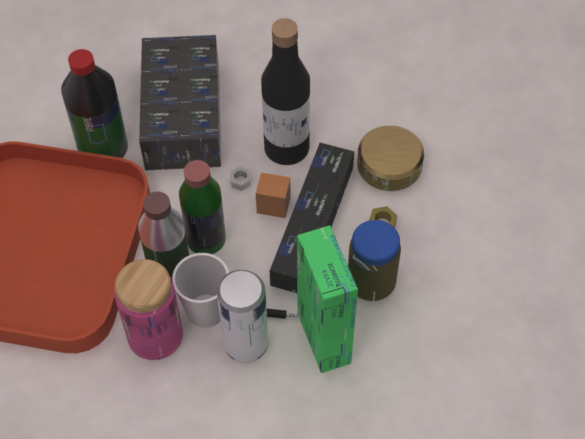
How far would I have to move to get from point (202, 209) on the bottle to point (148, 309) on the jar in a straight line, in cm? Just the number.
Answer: 15
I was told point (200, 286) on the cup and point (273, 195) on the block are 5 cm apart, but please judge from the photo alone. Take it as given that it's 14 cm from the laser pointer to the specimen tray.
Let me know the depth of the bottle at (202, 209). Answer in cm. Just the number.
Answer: 130
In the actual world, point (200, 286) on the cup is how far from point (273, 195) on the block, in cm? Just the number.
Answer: 15
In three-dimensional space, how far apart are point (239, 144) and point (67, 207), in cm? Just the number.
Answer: 24
